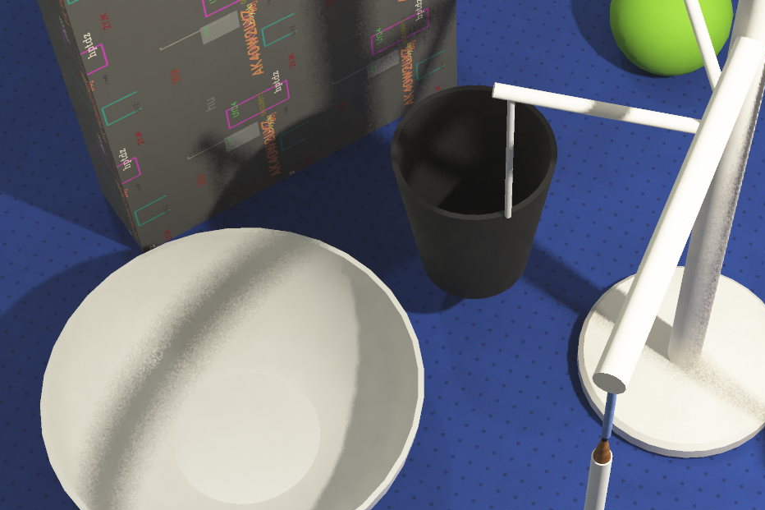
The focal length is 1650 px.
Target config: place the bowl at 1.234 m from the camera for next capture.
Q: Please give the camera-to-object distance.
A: 0.916 m
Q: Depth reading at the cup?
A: 0.911 m
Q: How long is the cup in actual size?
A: 0.111 m
